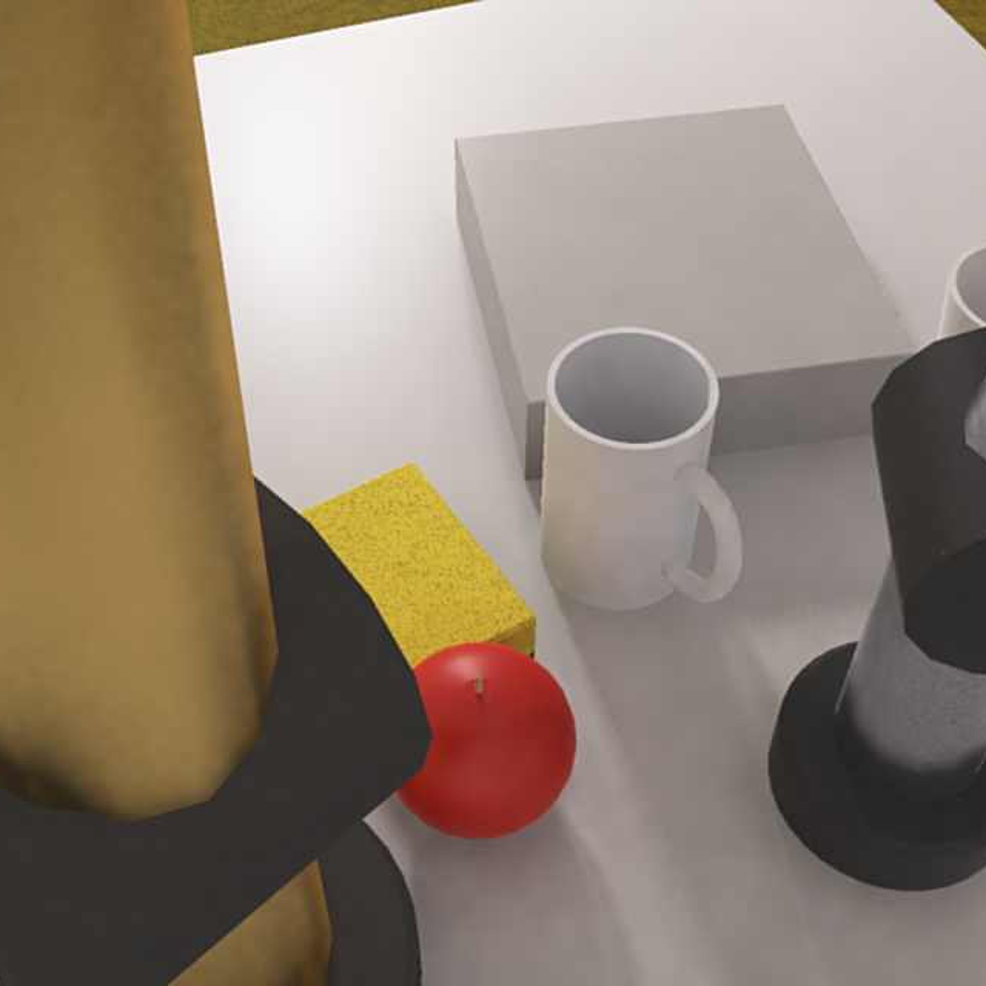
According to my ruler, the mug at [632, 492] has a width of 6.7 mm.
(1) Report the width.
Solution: 6.7 mm can't be right. It looks like about 6.7 centimeters.
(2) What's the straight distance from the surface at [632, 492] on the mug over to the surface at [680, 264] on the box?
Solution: 17.5 centimeters.
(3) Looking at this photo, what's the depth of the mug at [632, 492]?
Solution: 56.9 centimeters.
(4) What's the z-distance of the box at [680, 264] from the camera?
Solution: 70 centimeters.
